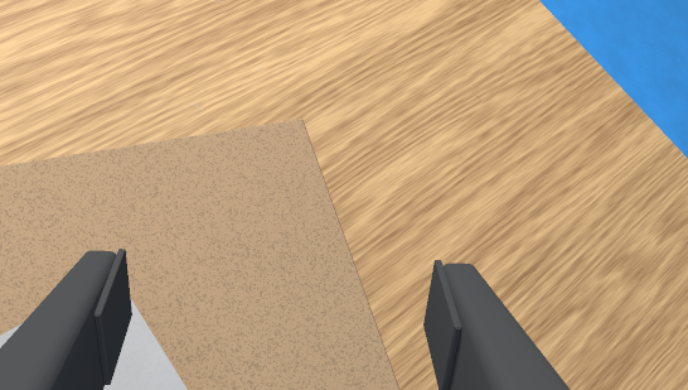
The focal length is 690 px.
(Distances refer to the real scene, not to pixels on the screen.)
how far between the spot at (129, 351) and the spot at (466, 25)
11.3 inches

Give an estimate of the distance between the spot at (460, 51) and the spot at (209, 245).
7.9 inches

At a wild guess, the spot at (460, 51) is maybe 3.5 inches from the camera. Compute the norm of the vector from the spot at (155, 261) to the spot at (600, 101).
11.1 inches

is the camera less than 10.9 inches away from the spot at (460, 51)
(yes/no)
no

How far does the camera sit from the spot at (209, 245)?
10.9 inches

